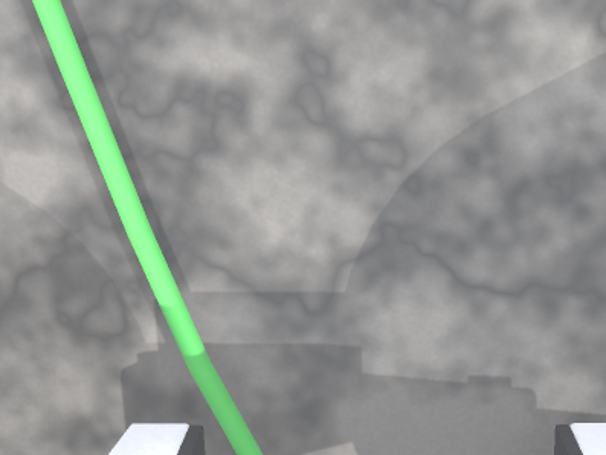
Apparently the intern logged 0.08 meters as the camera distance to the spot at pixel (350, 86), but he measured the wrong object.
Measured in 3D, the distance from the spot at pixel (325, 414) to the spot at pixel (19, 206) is 0.06 meters.
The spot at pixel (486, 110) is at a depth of 0.11 meters.
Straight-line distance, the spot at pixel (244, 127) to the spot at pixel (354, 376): 0.04 meters.
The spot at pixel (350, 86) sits 0.11 meters from the camera.
